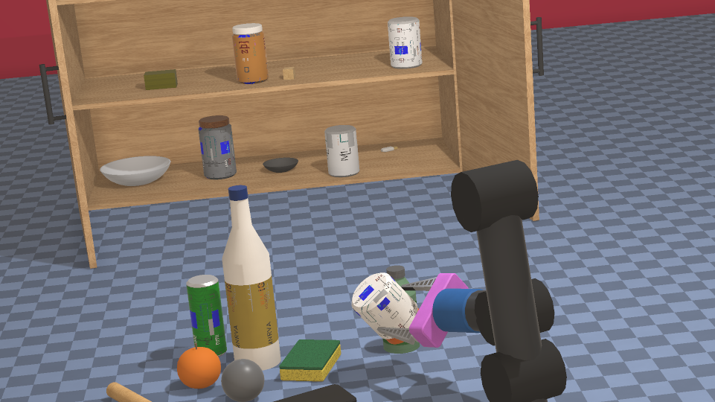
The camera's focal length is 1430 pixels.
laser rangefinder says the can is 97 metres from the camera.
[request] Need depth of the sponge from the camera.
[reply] Approx. 2.29 metres.
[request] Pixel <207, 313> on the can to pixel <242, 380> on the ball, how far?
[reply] Approx. 0.22 metres.
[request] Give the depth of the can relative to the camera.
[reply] 97 metres can't be right. It looks like about 2.37 metres.
